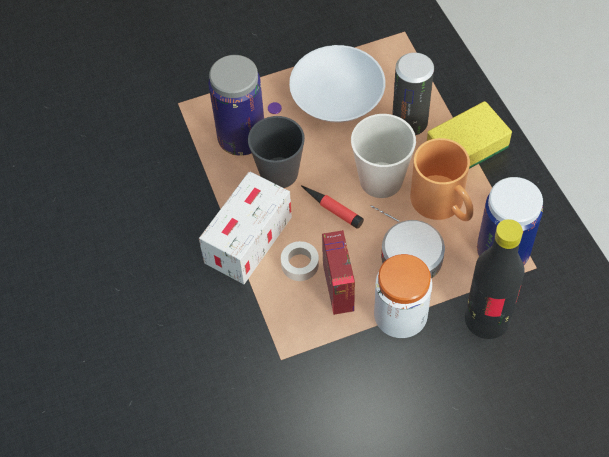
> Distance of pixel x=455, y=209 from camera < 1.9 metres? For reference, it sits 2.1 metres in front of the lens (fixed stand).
no
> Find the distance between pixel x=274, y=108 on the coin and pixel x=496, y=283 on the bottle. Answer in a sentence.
A straight line from pixel x=274, y=108 on the coin to pixel x=496, y=283 on the bottle would be 0.67 metres long.
